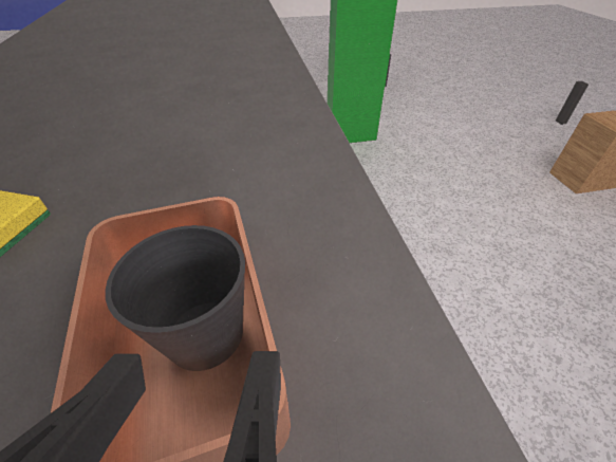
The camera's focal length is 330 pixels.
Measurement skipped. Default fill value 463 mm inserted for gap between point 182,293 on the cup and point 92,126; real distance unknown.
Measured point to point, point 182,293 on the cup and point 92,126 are 391 mm apart.
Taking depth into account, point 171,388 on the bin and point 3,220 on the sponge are 244 mm apart.
